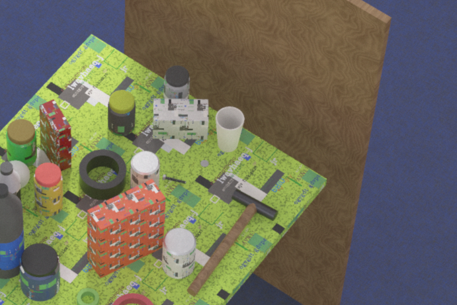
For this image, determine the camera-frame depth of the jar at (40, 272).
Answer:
About 5.32 m.
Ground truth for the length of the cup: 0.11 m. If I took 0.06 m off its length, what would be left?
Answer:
0.05 m.
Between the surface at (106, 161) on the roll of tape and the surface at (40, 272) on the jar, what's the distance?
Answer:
About 0.4 m.
